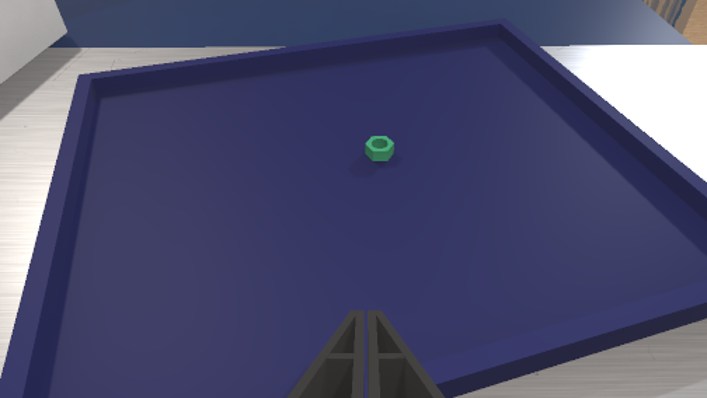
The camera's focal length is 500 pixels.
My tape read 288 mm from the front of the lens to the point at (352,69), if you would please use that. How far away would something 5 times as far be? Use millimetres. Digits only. 1440
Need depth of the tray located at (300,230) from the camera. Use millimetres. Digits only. 196
